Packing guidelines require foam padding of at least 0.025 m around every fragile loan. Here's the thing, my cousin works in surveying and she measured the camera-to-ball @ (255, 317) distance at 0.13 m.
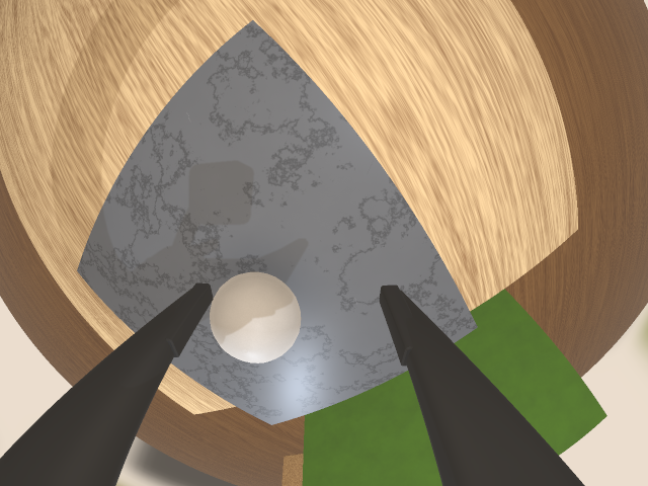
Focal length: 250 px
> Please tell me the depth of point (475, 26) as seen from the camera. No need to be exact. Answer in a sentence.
That's 0.11 m.
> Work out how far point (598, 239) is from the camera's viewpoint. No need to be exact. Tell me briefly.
Depth: 0.87 m.
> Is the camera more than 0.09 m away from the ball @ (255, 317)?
Yes
